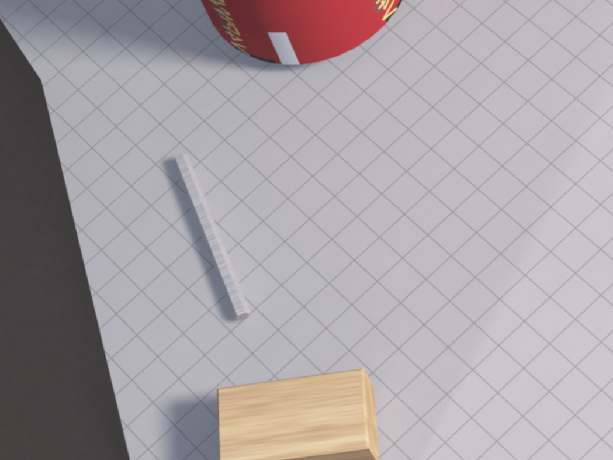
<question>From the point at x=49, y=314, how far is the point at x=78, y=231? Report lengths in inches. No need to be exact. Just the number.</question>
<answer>3</answer>
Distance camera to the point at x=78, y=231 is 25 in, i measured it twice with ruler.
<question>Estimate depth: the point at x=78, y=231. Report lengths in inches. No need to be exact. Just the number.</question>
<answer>25</answer>
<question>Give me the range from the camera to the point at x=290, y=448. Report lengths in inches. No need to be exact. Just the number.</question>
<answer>22</answer>
